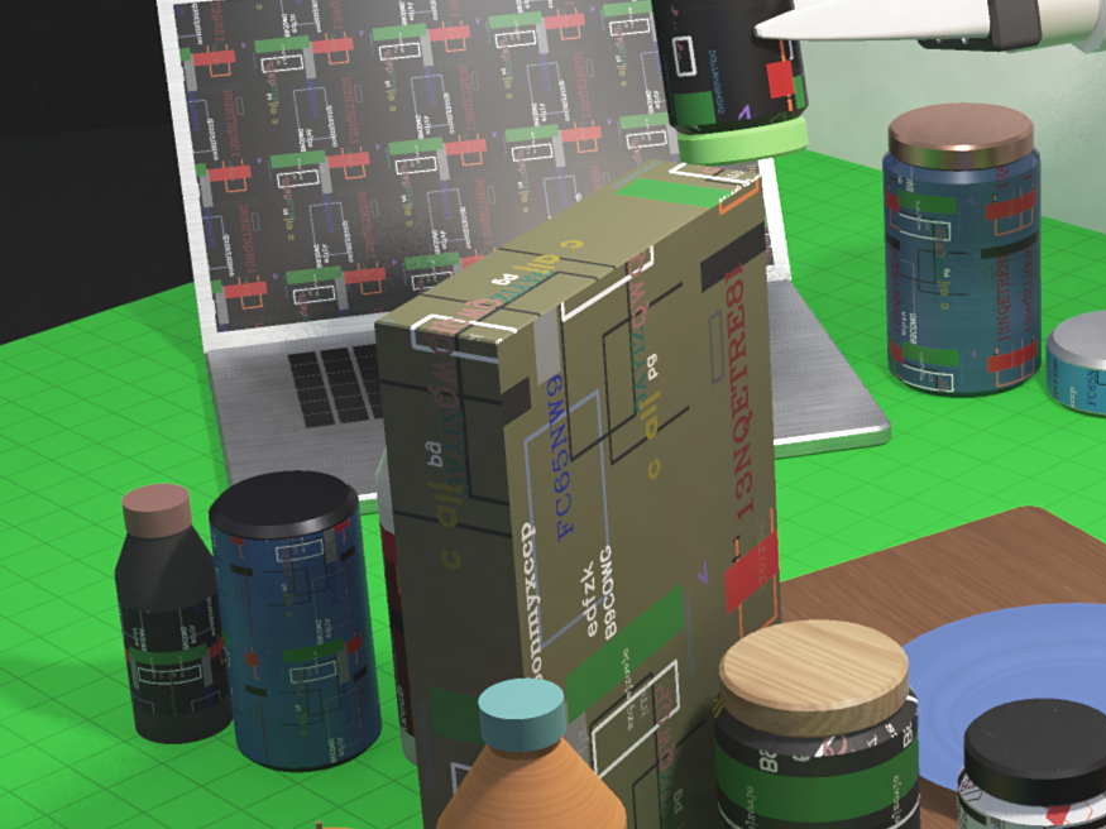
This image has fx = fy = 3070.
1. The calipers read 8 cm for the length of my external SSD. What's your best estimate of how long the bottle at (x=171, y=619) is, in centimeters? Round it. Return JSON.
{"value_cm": 12}
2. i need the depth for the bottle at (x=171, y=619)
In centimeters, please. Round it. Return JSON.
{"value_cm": 138}
